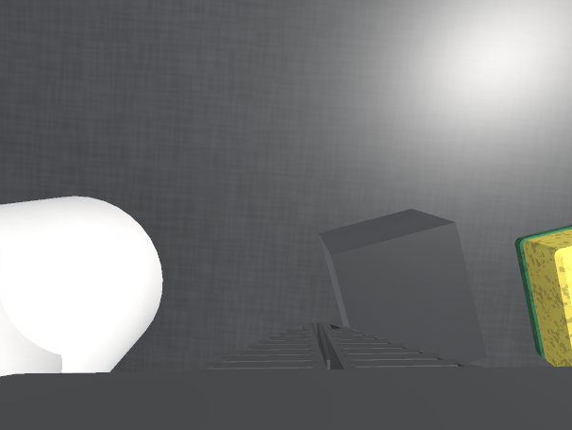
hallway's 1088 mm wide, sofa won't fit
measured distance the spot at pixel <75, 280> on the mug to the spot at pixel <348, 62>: 147 mm
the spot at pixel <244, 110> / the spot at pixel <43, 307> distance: 139 mm
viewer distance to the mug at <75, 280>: 125 mm
